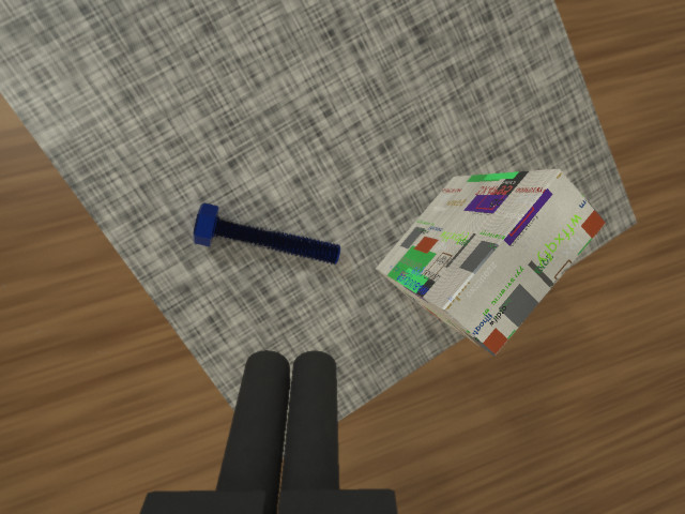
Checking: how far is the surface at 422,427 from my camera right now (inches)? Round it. 11
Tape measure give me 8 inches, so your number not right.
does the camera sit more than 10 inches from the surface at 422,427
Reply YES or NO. NO.
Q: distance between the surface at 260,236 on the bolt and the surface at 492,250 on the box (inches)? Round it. 3
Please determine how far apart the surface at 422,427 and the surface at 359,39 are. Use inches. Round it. 7
